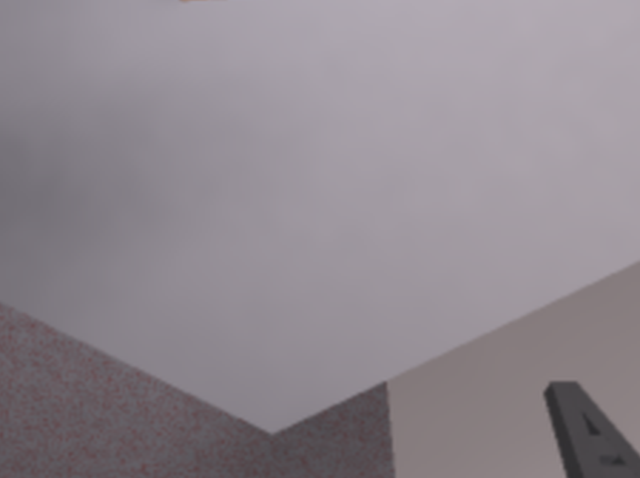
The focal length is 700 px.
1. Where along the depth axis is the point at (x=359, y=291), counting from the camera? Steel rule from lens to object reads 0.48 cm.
0.48 cm can't be right. It looks like about 0.477m.
